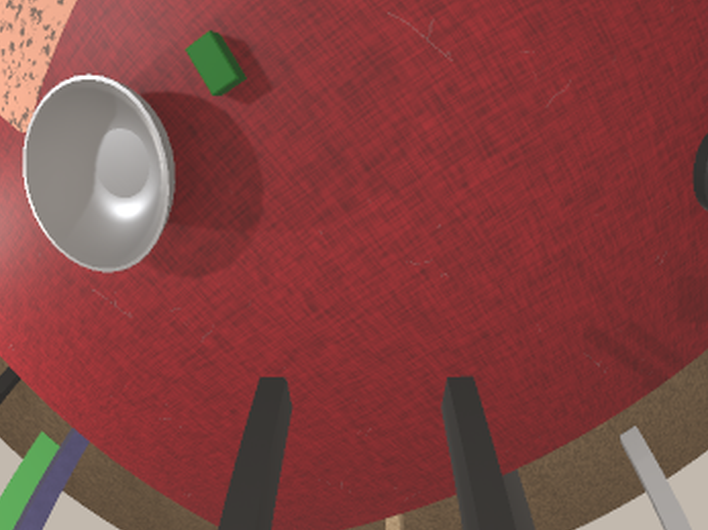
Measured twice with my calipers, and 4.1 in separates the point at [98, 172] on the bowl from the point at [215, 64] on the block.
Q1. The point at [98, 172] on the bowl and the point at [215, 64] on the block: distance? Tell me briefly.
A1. It comes to 4.1 in.

